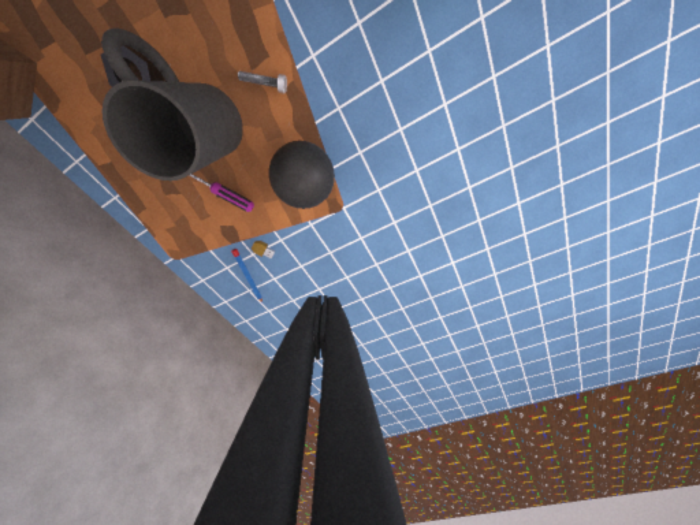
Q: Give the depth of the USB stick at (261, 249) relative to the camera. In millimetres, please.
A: 350 millimetres.
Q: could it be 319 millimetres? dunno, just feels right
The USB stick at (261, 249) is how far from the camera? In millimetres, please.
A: 350 millimetres.
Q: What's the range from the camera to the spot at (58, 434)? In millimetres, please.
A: 434 millimetres.
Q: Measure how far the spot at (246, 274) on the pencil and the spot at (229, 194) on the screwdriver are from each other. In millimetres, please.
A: 118 millimetres.
